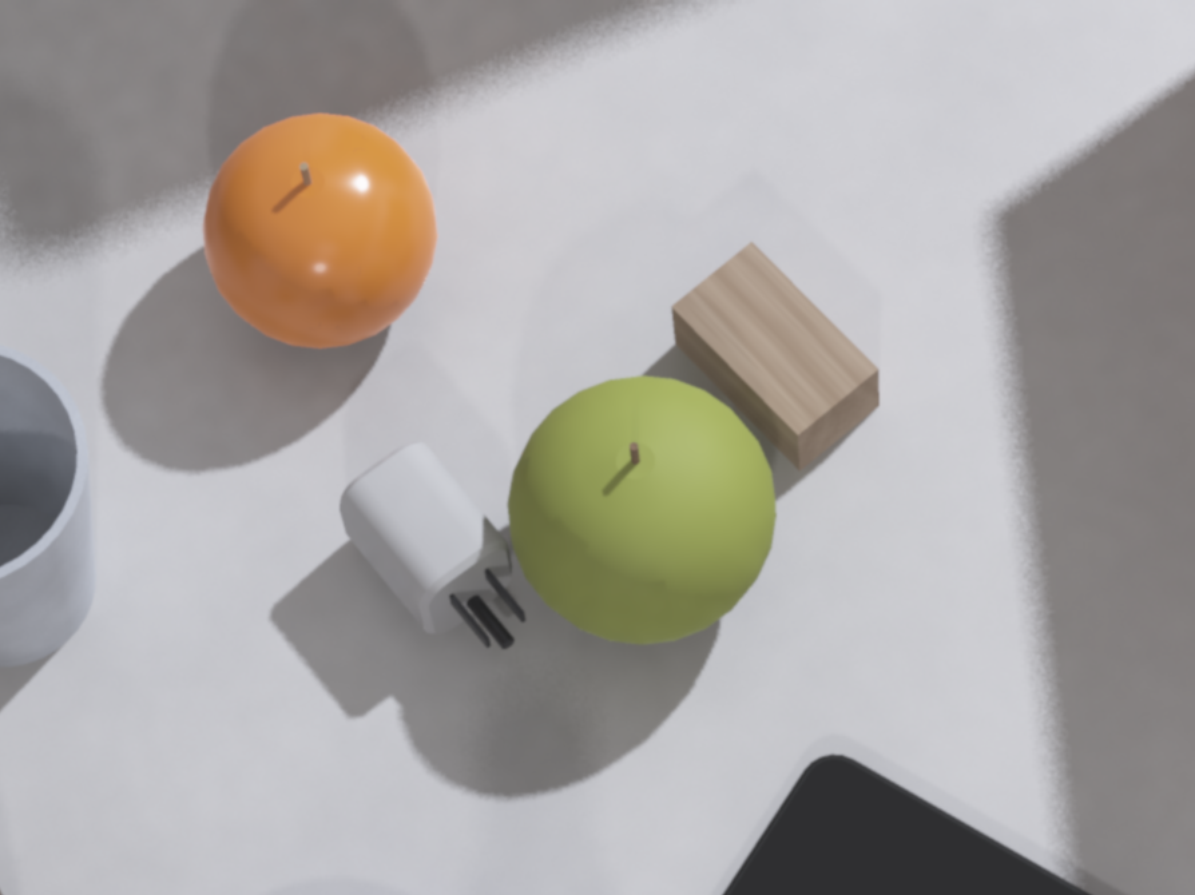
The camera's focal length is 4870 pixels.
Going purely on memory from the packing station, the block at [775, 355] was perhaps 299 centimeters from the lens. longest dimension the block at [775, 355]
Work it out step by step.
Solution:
Depth: about 144.0 cm
Edges: (703, 281), (848, 429)
Span in the image = sqrt((848 - 703)^2 + (429 - 281)^2) = 207 px
Physical span = depth * span in the image / focal length = 144.0 * 207 / 4870 = 6.1 cm
